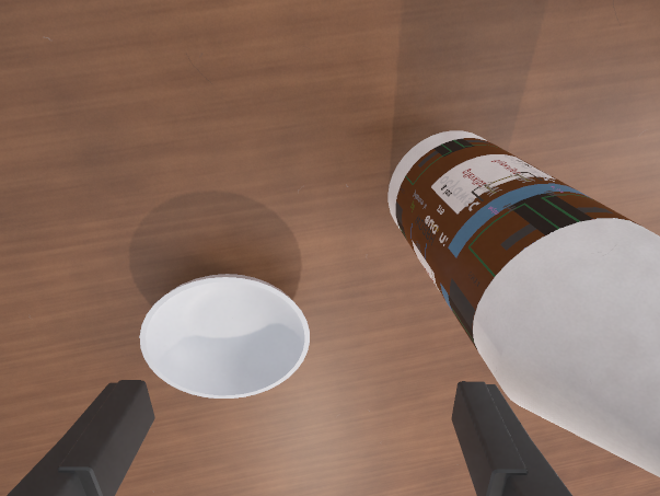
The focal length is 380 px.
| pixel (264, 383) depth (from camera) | 24.8 centimeters |
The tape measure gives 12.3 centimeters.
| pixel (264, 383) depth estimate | 12.3 centimeters |
